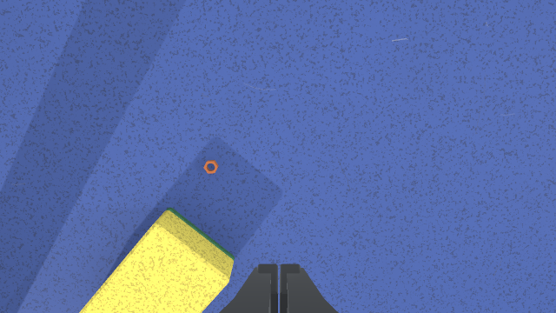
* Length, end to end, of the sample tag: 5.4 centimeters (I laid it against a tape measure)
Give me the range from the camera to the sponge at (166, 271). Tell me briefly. The sponge at (166, 271) sits about 26.2 centimeters away.
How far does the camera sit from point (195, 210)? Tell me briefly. It's about 29.3 centimeters away.
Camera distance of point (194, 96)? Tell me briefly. 27.6 centimeters or so.
